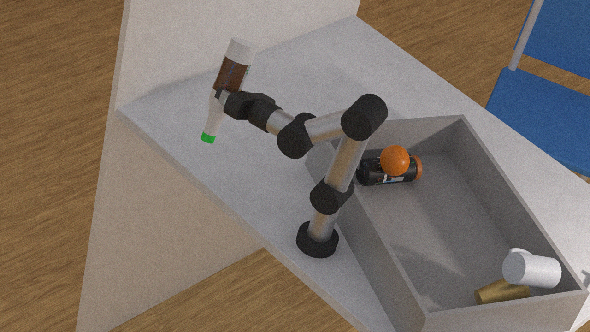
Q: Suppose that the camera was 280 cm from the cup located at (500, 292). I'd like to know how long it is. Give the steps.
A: Depth ≈ 280.0 cm (as stated)
Opposite edges: (474, 293), (527, 285)
Size in pixels = sqrt((527 - 474)^2 + (293 - 285)^2) = 54 px
Focal length ≈ 1210 px
Real size = depth * size in pixels / focal length = 280.0 * 54 / 1210 = 12.5 cm
